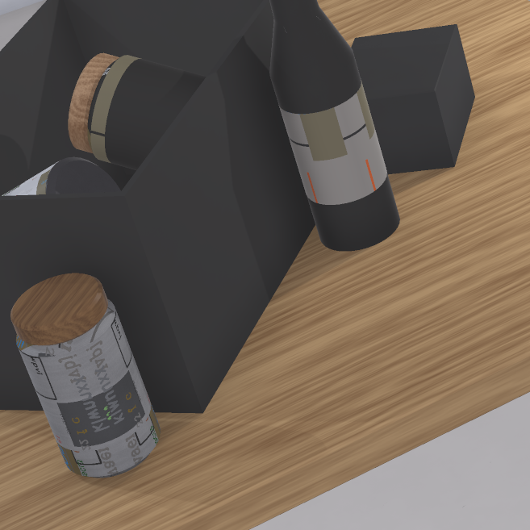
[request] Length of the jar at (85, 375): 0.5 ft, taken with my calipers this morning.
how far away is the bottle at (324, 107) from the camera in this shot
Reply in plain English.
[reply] 5.2 ft.
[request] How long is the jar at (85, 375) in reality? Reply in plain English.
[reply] That's given as 0.5 ft.
